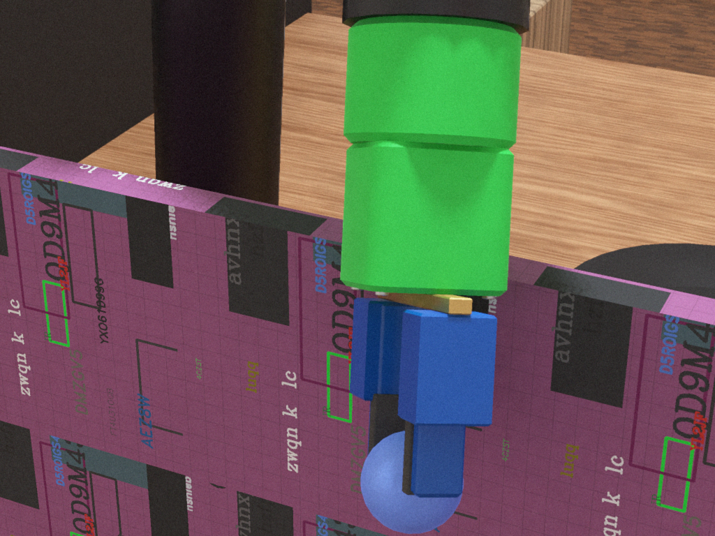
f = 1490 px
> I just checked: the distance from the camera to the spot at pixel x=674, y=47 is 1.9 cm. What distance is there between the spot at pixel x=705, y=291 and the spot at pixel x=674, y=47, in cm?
290 cm
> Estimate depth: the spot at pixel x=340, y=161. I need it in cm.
150 cm
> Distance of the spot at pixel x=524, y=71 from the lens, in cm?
173 cm
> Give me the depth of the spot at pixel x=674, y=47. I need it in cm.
Roughly 404 cm. The 1.9 cm figure must have the wrong number or unit.
